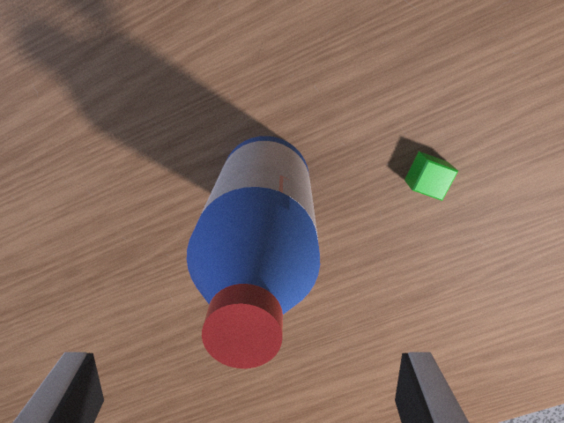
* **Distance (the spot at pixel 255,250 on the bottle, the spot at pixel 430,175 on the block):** 0.17 m
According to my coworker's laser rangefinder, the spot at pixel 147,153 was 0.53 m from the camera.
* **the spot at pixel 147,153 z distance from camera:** 0.53 m
